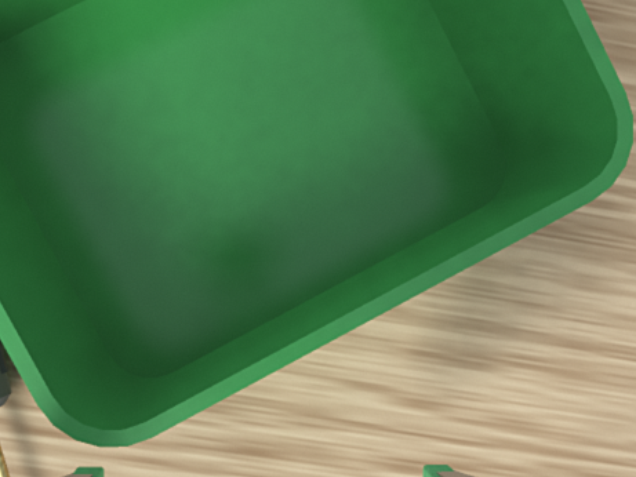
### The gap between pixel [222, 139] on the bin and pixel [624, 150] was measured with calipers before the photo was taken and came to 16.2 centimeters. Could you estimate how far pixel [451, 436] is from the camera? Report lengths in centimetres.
28.5

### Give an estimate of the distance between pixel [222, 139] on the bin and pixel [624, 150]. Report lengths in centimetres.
16.2

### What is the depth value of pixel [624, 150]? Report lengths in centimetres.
20.7

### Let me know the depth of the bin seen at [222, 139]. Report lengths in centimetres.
27

